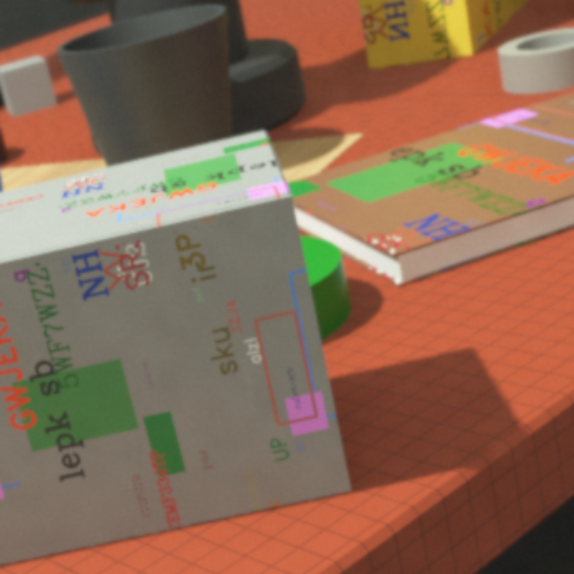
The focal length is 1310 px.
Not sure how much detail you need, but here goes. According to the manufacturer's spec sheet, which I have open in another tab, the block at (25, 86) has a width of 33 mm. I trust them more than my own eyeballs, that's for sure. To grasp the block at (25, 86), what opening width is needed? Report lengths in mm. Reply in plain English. 33 mm, as you mentioned.
